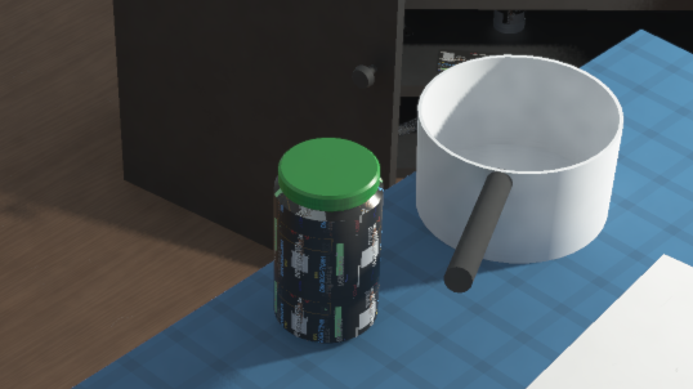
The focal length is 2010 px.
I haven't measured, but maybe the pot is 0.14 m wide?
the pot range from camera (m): 1.78
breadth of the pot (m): 0.16
